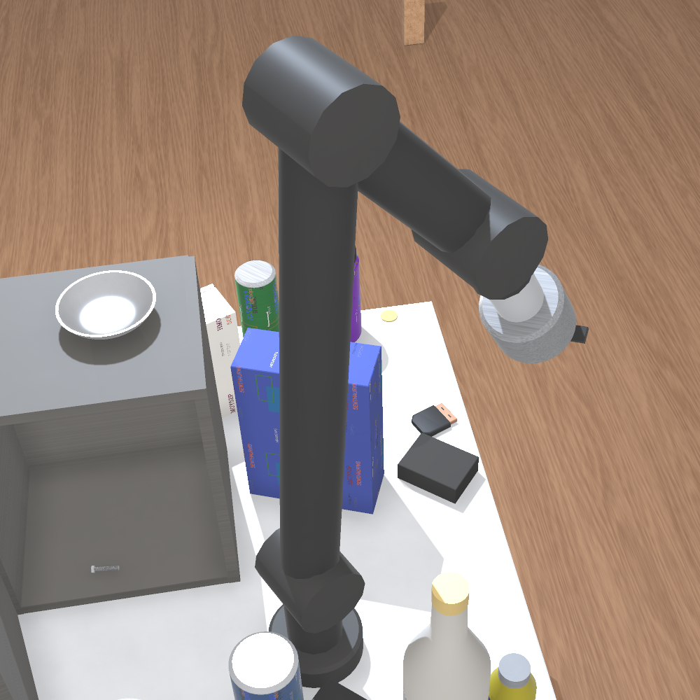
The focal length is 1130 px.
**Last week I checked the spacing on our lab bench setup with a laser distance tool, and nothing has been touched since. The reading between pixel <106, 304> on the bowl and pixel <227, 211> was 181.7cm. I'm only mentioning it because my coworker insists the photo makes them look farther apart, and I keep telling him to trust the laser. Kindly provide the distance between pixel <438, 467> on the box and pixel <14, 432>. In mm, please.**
About 500 millimeters.

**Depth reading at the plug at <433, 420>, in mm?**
About 1417 millimeters.

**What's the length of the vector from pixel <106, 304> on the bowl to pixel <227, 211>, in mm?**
1817 millimeters.

